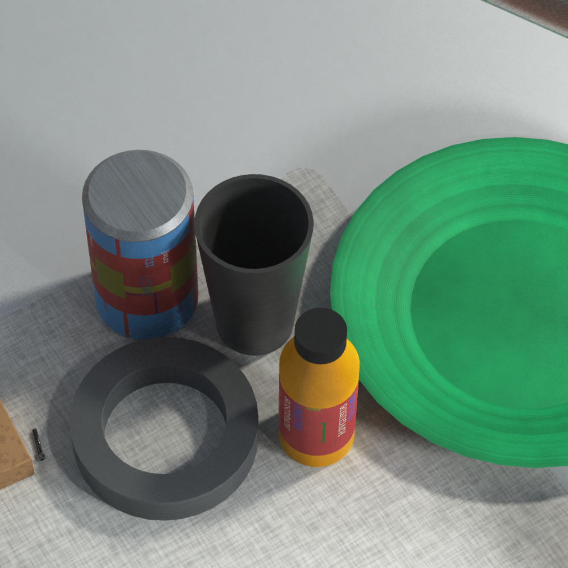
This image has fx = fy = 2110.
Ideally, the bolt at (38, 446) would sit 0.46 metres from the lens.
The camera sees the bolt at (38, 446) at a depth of 1.29 metres.
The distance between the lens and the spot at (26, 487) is 1.28 metres.
